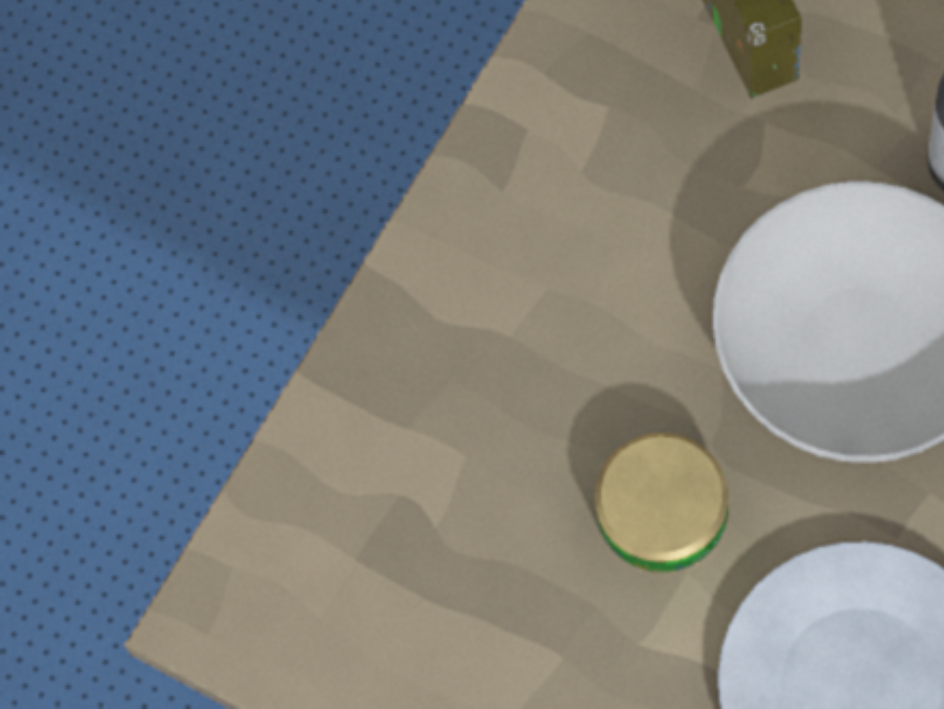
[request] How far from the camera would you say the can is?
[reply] 190 cm
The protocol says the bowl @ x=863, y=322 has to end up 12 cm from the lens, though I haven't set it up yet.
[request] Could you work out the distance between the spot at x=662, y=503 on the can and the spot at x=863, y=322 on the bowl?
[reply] 19 cm
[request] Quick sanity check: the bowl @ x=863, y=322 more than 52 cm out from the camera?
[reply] yes
